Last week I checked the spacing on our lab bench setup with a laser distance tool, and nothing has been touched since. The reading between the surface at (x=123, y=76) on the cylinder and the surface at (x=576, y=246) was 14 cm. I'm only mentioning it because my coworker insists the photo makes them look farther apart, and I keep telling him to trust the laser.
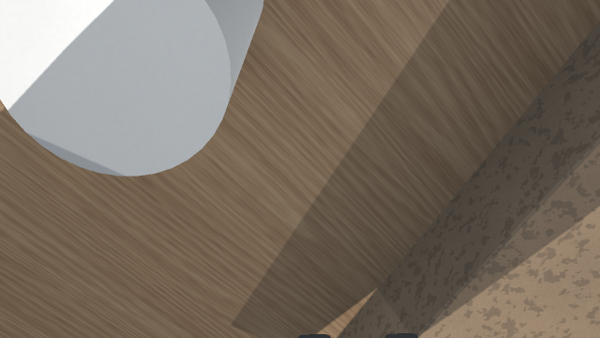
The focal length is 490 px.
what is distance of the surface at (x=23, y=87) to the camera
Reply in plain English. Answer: It's 8 cm away.
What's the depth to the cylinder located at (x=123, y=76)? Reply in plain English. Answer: The depth is 8 cm.
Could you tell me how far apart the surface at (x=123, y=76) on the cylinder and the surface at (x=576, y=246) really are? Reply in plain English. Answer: 14 cm
